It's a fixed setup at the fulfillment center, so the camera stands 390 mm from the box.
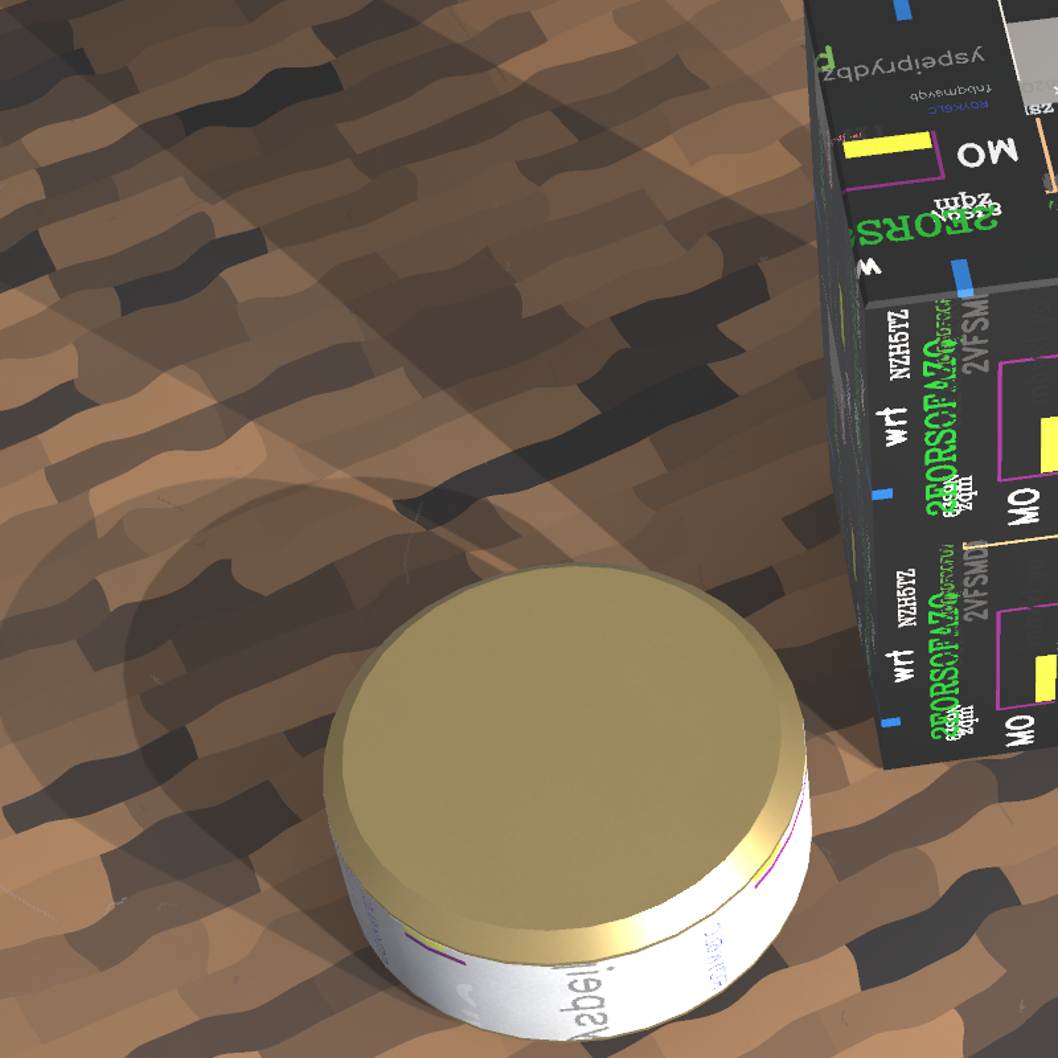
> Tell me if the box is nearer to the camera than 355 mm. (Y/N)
N
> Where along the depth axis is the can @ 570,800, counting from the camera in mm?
421 mm
